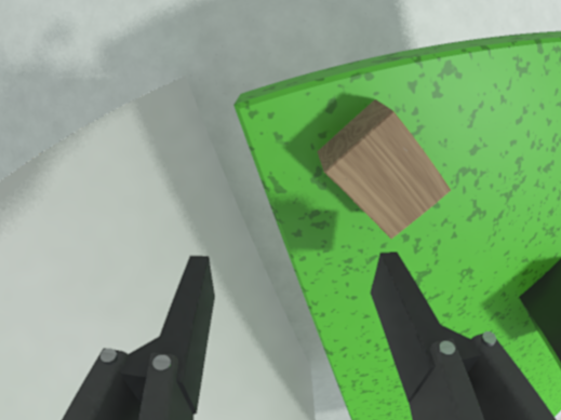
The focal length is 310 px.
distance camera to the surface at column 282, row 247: 98.7 cm
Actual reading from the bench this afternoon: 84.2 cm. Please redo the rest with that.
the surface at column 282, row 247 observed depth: 84.2 cm
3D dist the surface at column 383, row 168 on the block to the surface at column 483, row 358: 5.9 cm
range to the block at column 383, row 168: 8.8 cm
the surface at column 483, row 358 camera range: 5.8 cm
